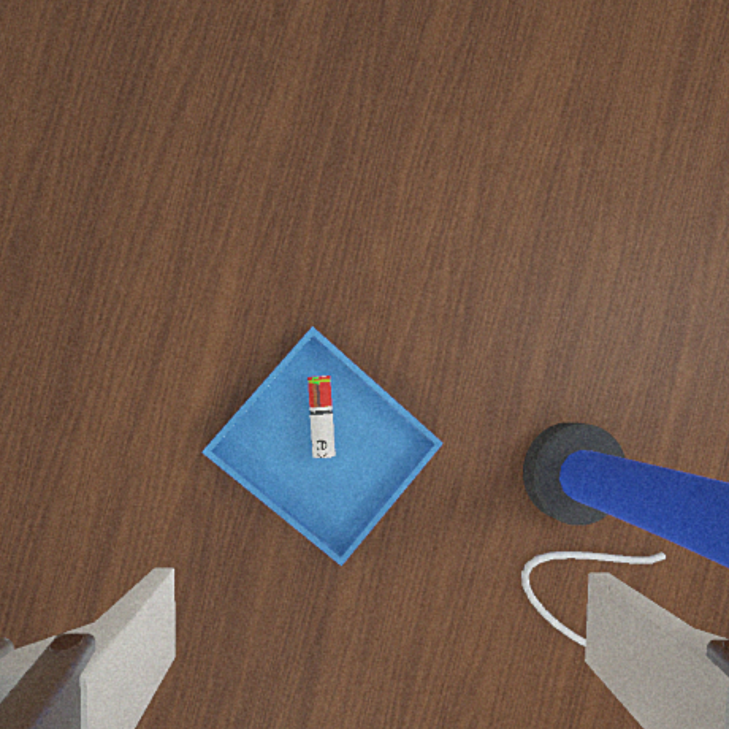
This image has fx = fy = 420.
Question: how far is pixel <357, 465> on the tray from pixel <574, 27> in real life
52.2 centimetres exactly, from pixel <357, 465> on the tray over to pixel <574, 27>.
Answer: 52.2 centimetres

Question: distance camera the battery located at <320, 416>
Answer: Approx. 39.2 centimetres

